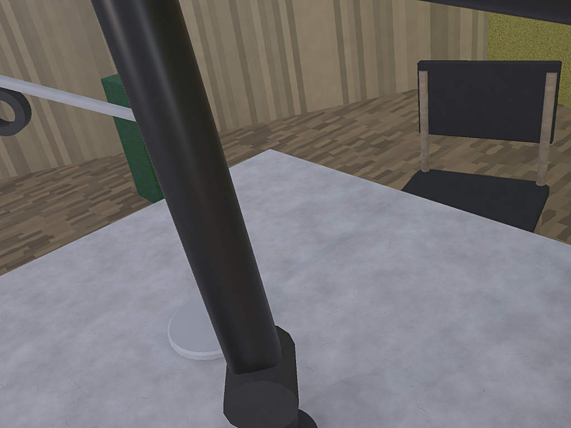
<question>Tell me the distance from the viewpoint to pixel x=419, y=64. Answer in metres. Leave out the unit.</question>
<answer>1.695</answer>
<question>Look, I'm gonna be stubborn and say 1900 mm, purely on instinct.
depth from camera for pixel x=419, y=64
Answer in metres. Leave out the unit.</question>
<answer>1.695</answer>
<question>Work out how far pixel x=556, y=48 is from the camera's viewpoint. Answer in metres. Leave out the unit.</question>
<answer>3.313</answer>
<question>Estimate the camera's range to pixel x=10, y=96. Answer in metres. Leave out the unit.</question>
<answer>0.577</answer>
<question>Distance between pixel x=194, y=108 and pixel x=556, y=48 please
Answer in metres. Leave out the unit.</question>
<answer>3.6</answer>
